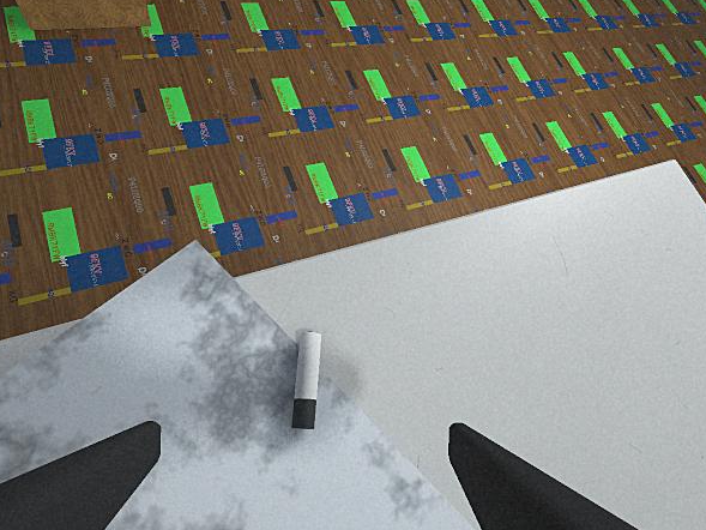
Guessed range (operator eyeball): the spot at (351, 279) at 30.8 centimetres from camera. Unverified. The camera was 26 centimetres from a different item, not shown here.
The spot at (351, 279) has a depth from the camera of 22.6 centimetres.
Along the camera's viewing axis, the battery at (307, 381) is 18.8 centimetres out.
